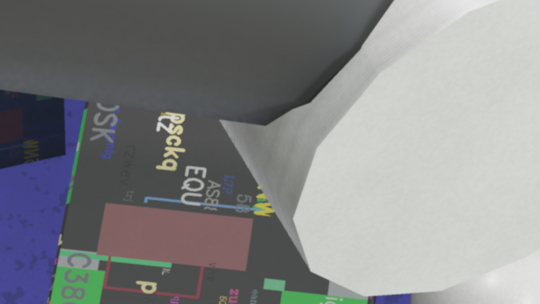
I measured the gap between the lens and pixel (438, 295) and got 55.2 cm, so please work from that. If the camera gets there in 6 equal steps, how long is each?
9.2 cm
